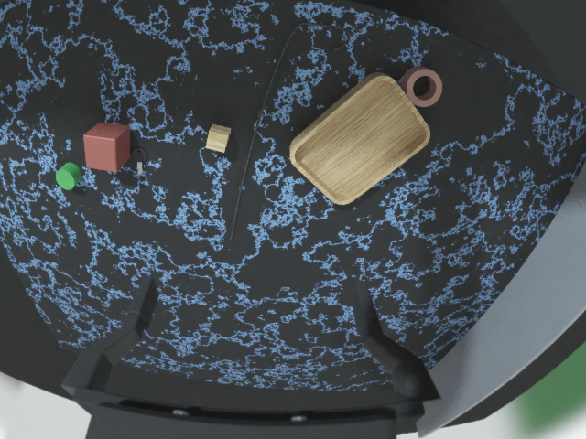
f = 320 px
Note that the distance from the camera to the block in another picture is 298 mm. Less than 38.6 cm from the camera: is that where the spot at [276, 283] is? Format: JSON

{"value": false}

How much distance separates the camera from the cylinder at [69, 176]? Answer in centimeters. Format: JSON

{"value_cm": 39.5}

